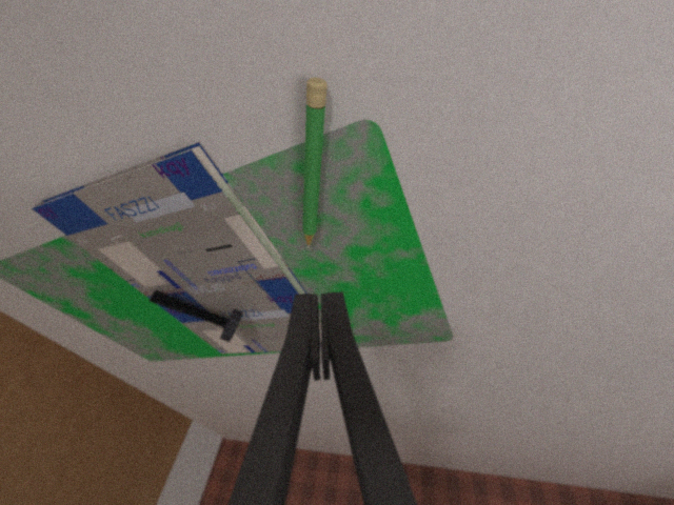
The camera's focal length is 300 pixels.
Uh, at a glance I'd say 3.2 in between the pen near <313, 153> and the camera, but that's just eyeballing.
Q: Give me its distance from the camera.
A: About 6.1 in
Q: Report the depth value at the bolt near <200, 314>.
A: About 10.3 in
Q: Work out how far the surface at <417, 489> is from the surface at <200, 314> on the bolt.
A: About 28.1 in
